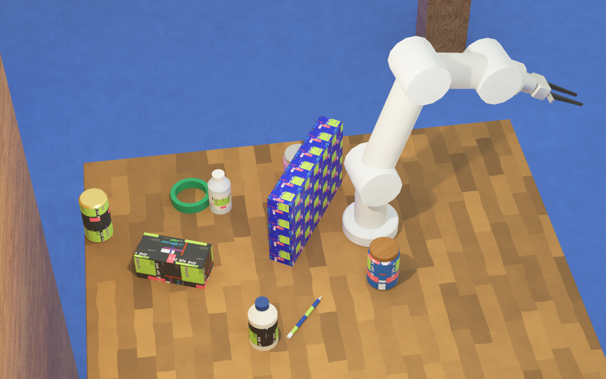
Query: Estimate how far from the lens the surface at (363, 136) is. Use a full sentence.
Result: The depth at the surface at (363, 136) is 3 m.
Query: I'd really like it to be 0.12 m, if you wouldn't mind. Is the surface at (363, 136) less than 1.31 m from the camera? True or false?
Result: False.
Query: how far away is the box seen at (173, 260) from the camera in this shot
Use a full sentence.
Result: The camera is separated from the box seen at (173, 260) by 2.61 m.
